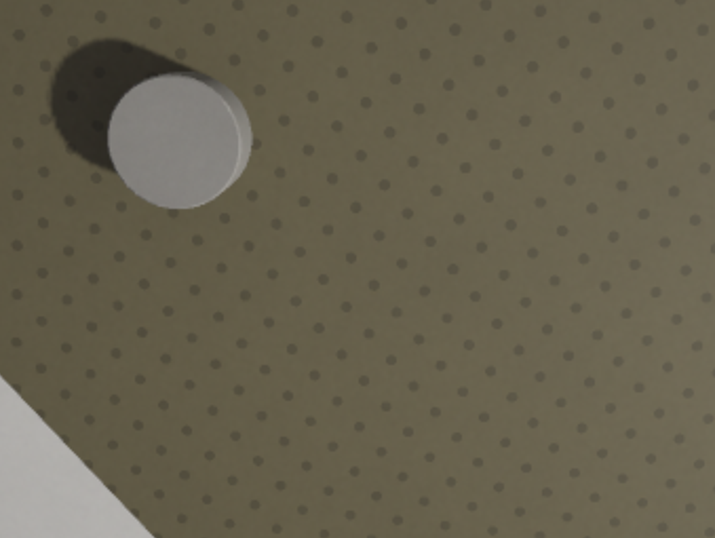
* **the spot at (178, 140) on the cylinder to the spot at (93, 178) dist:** 5cm
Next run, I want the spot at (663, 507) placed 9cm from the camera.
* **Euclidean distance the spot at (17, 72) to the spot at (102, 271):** 8cm
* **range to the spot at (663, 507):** 40cm
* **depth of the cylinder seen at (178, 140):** 36cm
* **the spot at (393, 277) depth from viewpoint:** 39cm
